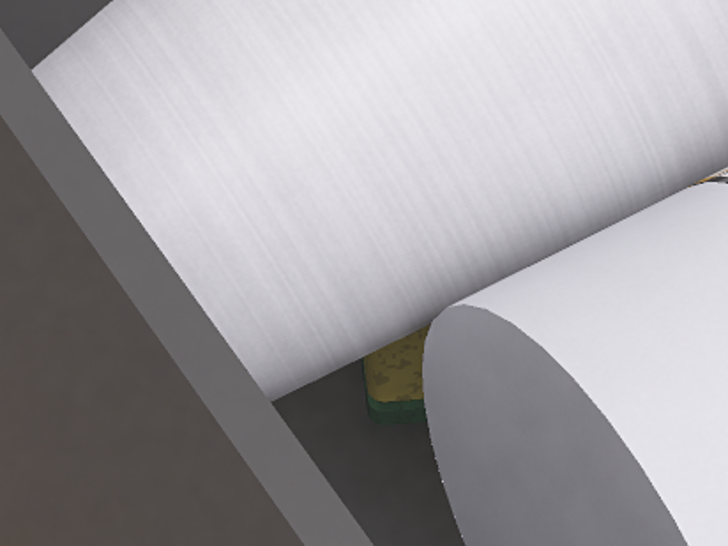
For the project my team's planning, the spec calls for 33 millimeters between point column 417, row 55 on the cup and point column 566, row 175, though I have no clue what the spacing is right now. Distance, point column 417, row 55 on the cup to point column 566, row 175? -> ~28 millimeters.
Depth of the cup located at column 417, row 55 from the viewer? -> ~451 millimeters.
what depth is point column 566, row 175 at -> ~461 millimeters.
